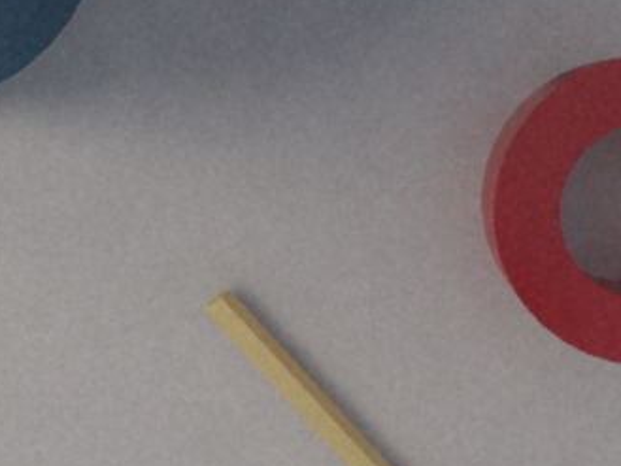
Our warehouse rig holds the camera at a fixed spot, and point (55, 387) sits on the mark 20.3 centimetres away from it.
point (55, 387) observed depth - 20.3 centimetres.
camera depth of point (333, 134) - 19.2 centimetres.
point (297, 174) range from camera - 19.4 centimetres.
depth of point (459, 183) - 19.2 centimetres.
